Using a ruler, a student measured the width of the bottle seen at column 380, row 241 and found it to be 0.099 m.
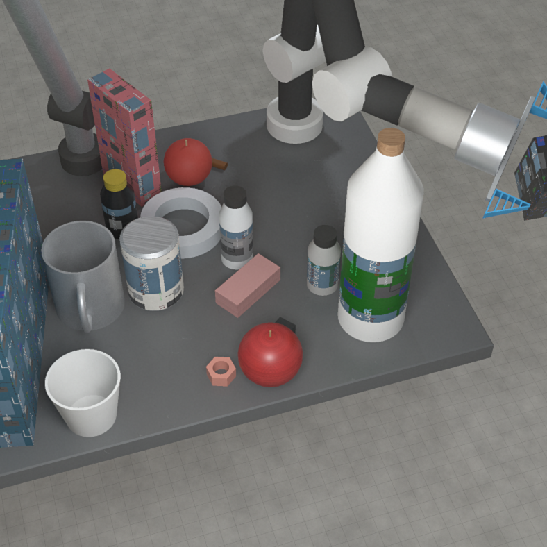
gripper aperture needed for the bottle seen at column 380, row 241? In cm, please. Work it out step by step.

Actual size: about 9.9 cm (as stated)
No estimate is needed, so the answer is 9.9 cm.
